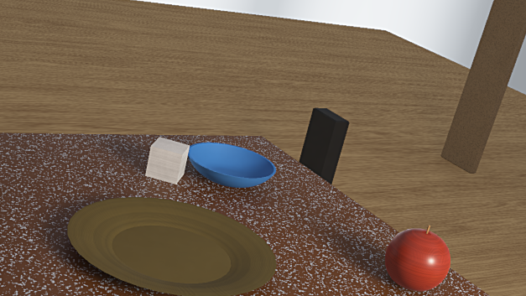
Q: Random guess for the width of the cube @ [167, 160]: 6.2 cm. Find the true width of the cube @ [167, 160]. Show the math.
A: Distance ~ 113.9 cm
Opposite edges: (149, 155), (184, 165)
Span in the image = sqrt((184 - 149)**2 + (165 - 155)**2) = 36 px
Focal length ~ 850 px
Actual span = distance * span in the image / focal length = 113.9 * 36 / 850 = 4.8 cm
